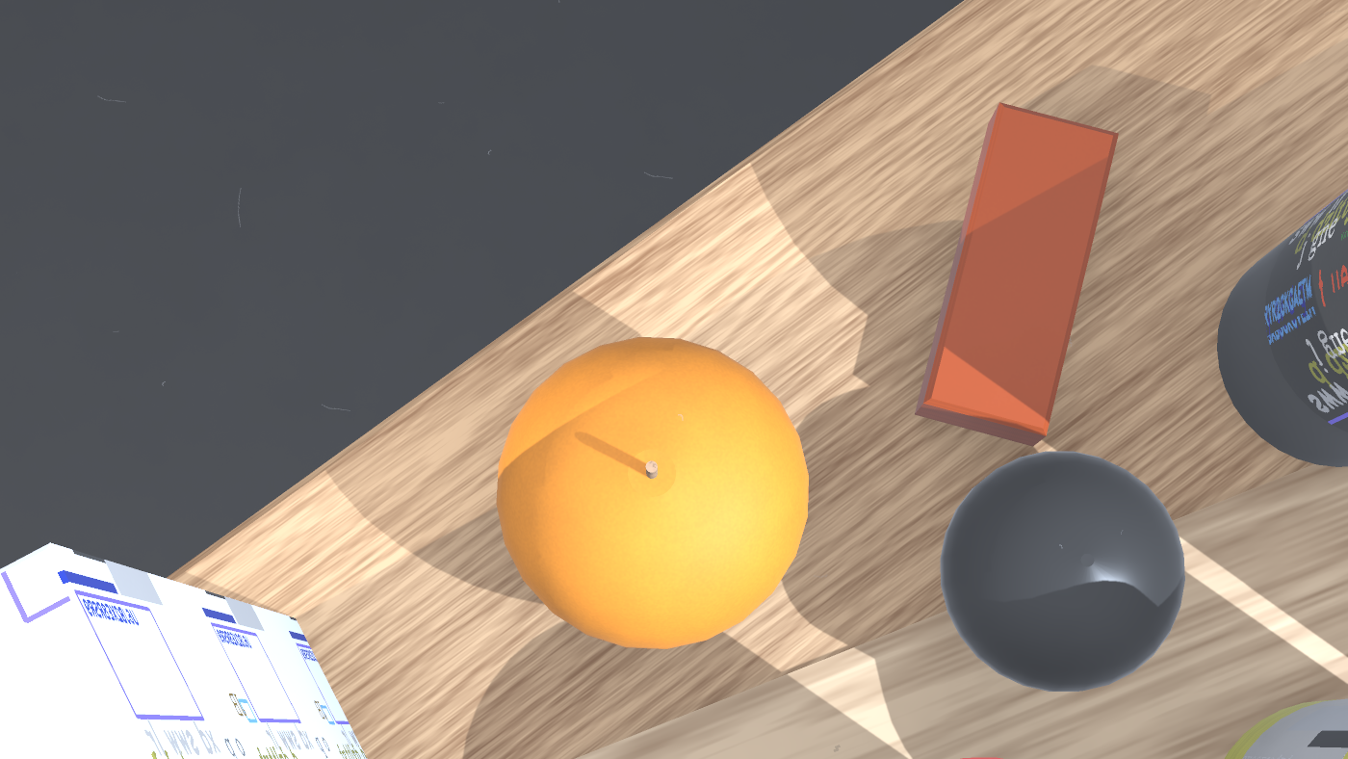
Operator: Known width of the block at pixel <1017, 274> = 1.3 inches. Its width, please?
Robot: 1.3 inches
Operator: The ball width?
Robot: About 2.2 inches
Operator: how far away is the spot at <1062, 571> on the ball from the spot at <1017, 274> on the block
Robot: About 3.5 inches
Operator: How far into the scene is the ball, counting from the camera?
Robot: About 17 inches
